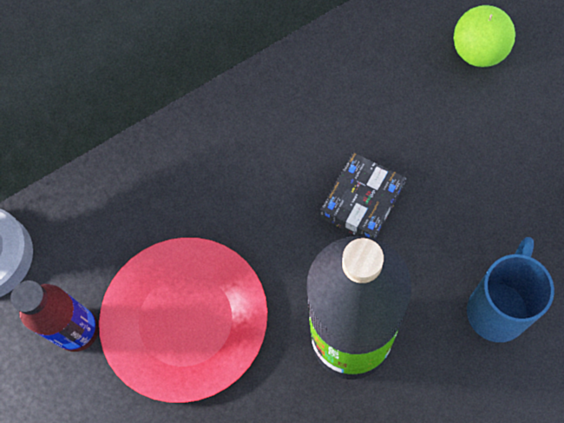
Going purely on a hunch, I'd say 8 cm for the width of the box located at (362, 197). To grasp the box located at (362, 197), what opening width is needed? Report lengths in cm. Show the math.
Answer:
Depth ≈ 88.8 cm
Edges: (335, 183), (390, 211)
Apparent size = sqrt((390 - 335)^2 + (211 - 183)^2) = 62 px
Focal length ≈ 760 px
True size = depth * apparent size / focal length = 88.8 * 62 / 760 = 7.2 cm
